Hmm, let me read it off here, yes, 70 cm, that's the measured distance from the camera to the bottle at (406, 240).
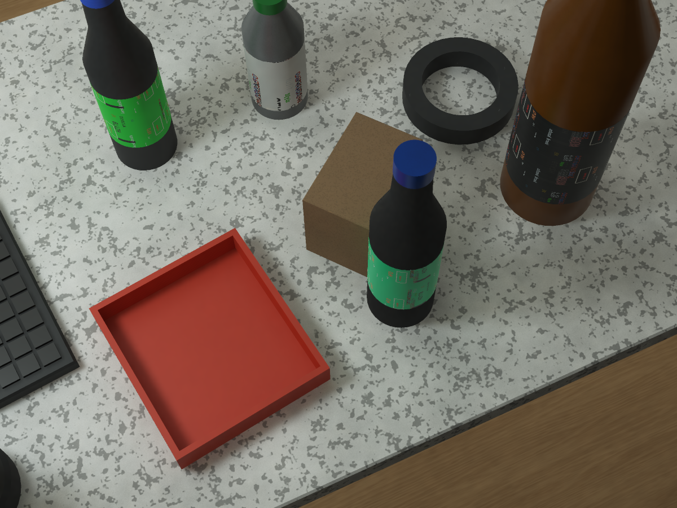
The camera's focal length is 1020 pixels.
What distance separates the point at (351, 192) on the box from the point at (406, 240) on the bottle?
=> 9.9 cm
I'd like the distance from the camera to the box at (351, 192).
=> 78.4 cm from the camera.
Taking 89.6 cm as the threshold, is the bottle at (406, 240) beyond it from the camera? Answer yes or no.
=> No.
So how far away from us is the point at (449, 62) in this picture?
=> 93.5 cm.
